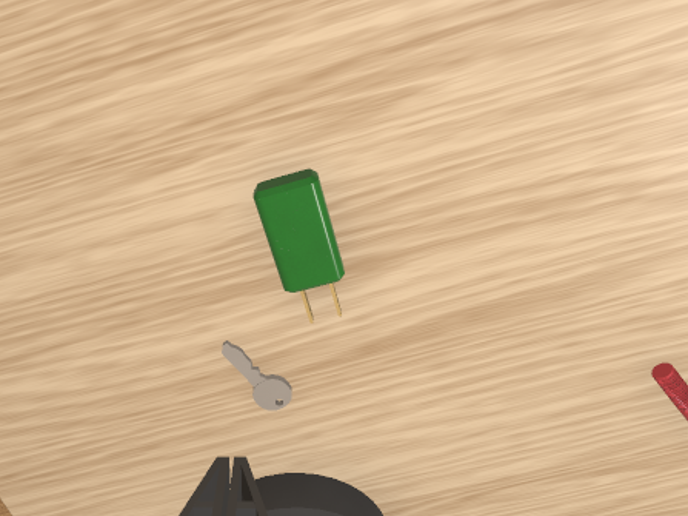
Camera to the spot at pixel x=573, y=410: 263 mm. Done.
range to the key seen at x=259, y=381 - 243 mm.
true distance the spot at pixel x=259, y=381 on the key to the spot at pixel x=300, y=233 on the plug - 67 mm.
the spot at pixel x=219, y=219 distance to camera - 218 mm.
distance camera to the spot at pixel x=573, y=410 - 263 mm.
